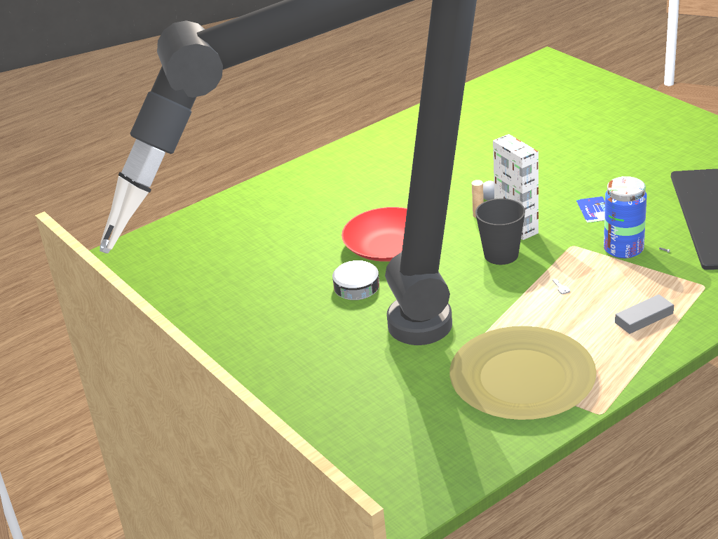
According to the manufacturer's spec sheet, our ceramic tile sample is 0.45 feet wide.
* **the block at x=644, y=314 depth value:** 6.9 feet
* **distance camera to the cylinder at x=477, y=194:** 7.9 feet
